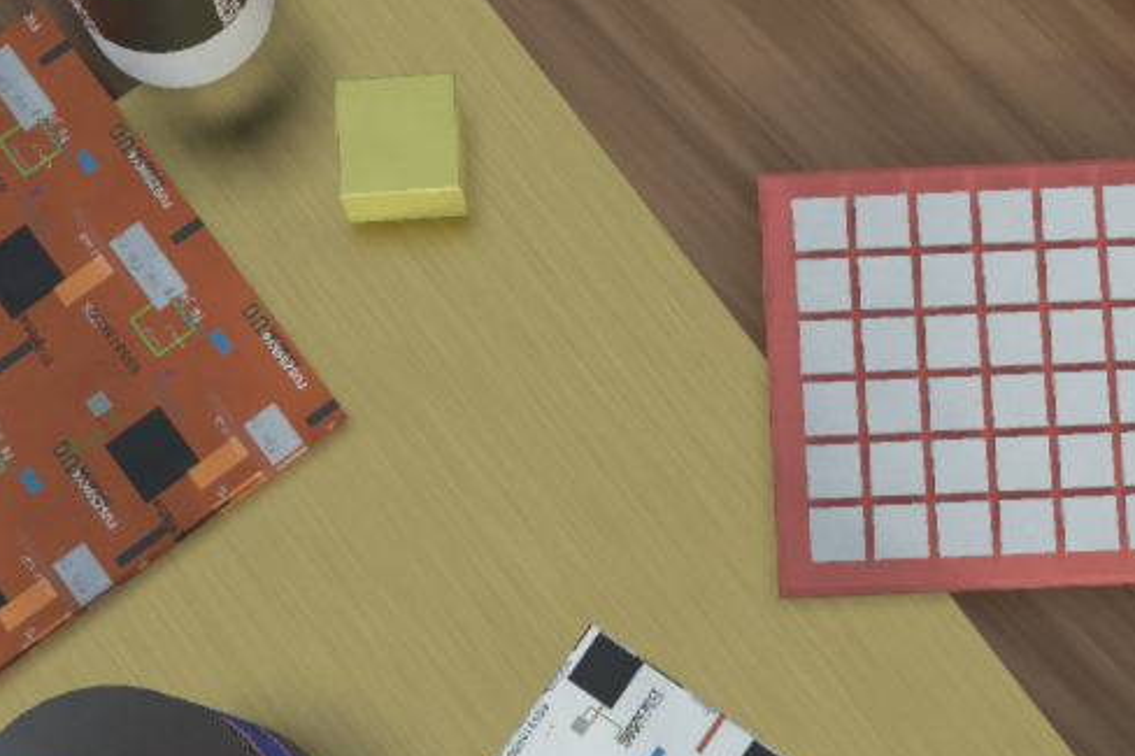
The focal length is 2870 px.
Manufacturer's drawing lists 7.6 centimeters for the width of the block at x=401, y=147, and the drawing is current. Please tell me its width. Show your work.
Actual size: about 7.6 cm (your figure)
No estimate is needed, so the answer is 7.6 cm.
